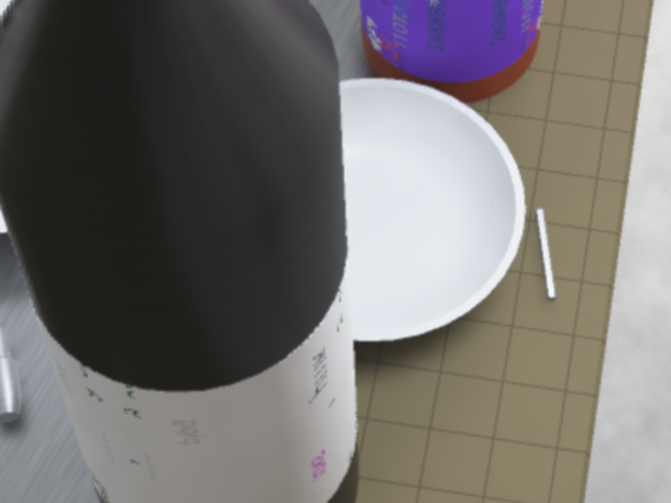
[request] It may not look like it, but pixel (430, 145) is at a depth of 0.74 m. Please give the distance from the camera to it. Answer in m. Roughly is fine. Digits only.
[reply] 0.74
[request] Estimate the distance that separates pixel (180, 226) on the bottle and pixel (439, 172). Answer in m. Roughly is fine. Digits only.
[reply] 0.29
